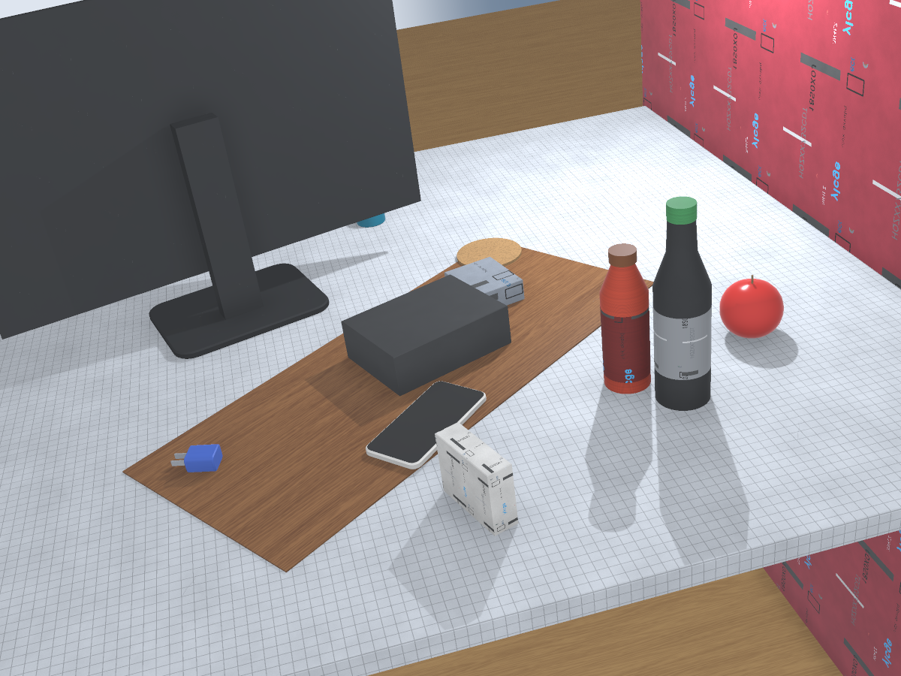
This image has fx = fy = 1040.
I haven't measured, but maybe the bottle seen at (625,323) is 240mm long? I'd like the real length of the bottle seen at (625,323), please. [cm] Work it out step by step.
Distance ≈ 113.2 cm
Edges: (621, 243), (628, 393)
Apparent size = √((628 − 621)² + (393 − 243)²) = 150 px
True size = distance × apparent size ÷ focal length = 113.2 × 150 ÷ 1040 = 16.3 cm
